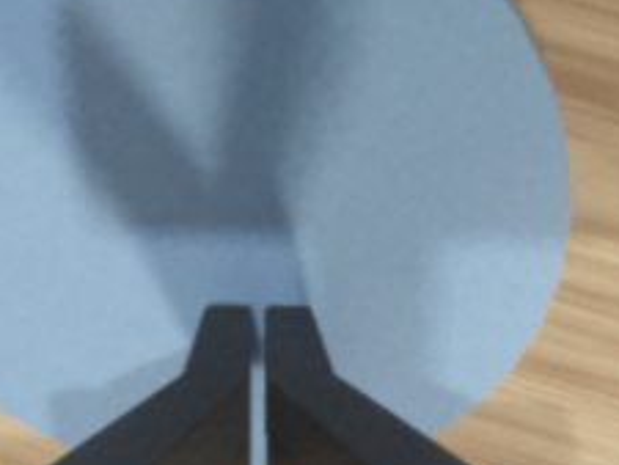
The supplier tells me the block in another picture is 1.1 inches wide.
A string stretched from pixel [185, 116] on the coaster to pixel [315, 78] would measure 0.7 inches.
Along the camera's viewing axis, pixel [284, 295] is 5.6 inches out.
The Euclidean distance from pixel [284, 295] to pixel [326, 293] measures 0.2 inches.
